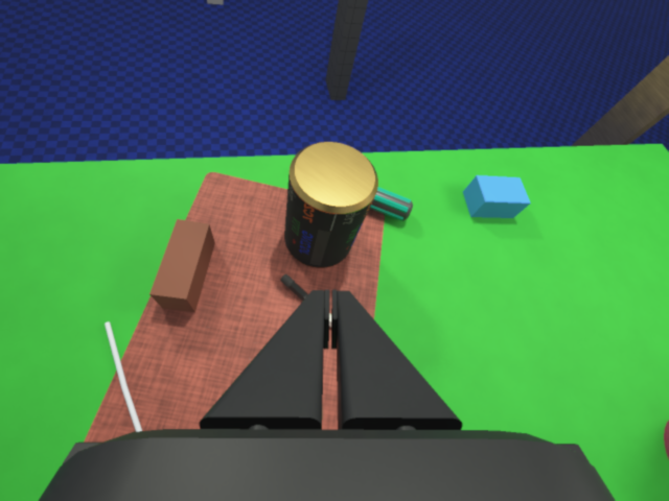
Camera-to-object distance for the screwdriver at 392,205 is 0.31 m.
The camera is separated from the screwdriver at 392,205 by 0.31 m.
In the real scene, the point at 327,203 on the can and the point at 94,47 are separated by 1.63 m, point to point.
